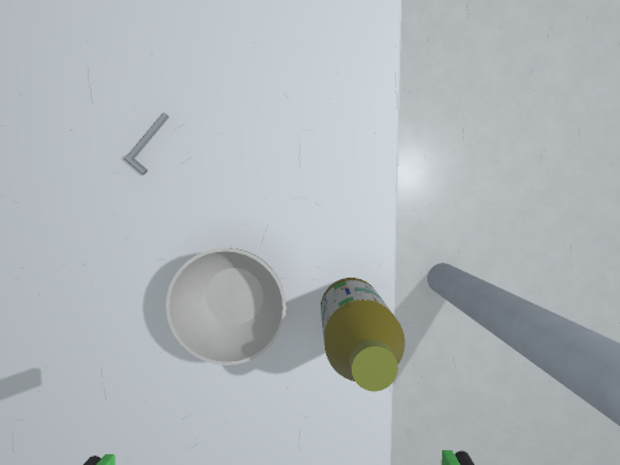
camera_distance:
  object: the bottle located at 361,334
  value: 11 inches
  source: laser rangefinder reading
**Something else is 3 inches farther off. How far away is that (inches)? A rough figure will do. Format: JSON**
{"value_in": 14}

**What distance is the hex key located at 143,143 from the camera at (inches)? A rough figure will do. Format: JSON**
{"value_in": 15}

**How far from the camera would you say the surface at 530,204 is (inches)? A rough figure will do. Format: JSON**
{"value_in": 46}

